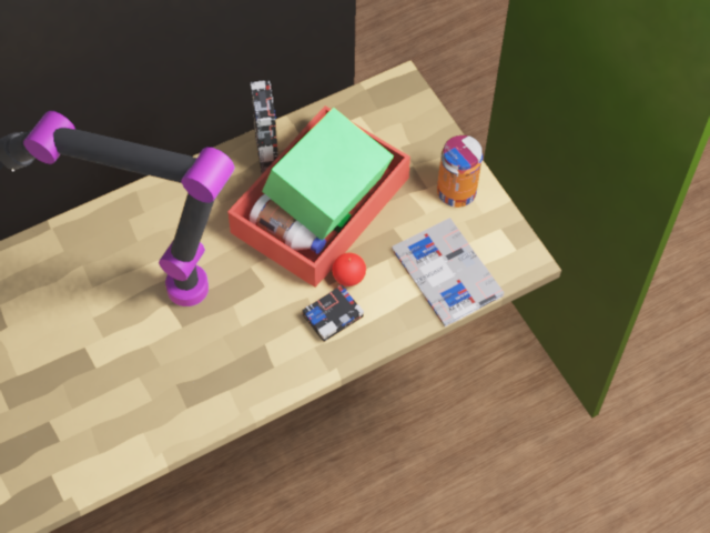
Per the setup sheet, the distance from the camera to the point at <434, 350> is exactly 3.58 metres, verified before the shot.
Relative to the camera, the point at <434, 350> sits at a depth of 3.58 metres.
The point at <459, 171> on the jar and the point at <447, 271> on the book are 0.19 metres apart.
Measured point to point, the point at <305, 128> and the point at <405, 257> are 0.32 metres apart.
